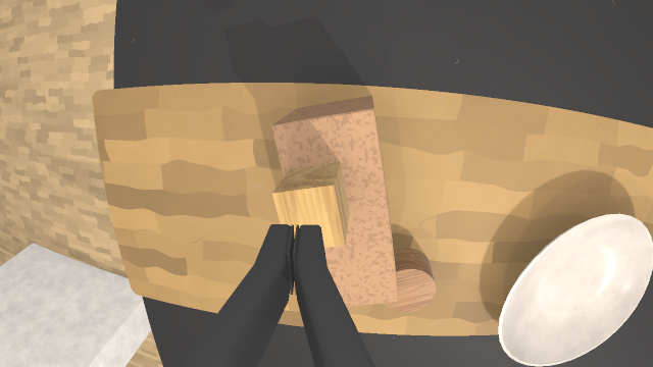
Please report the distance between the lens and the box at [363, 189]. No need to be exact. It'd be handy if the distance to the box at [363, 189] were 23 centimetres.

17 centimetres

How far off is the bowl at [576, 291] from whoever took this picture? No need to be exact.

25 centimetres

